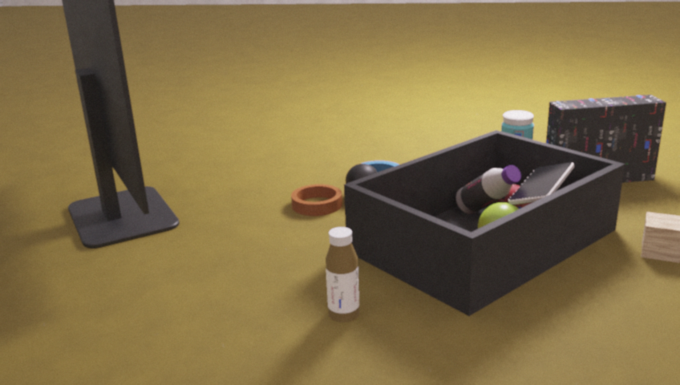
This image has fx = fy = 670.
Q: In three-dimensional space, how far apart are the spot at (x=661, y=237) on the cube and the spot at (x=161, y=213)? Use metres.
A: It's about 0.86 m.
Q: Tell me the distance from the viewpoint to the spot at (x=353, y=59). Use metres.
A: 2.47 m, roughly.
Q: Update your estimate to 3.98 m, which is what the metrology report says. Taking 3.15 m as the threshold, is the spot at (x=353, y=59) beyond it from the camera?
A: yes
